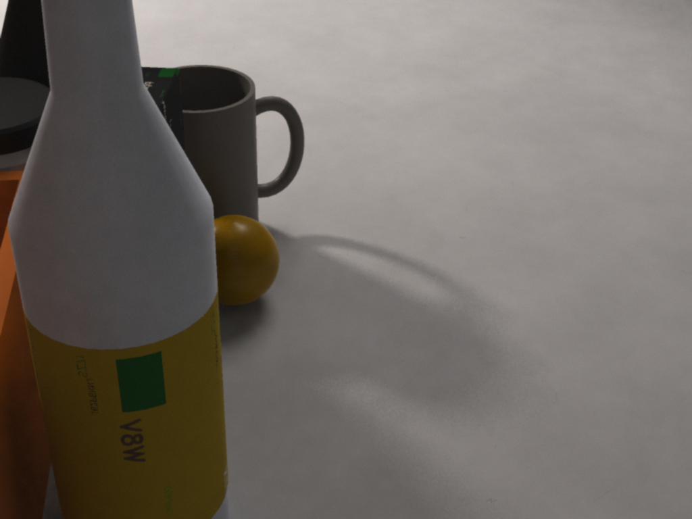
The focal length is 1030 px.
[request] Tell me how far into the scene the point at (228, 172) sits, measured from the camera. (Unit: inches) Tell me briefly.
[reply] Maybe 25.9 inches.
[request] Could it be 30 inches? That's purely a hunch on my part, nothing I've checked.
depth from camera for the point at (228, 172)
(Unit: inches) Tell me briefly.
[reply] It's 25.9 inches away.
